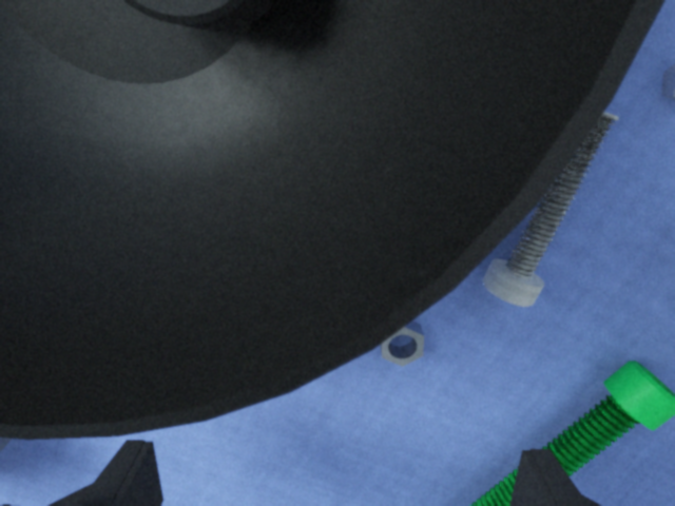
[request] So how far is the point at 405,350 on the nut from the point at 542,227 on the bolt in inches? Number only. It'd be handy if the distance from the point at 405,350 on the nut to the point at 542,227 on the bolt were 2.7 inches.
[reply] 2.2
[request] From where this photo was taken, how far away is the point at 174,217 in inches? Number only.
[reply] 4.2
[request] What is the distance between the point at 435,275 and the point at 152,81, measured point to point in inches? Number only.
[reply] 3.5
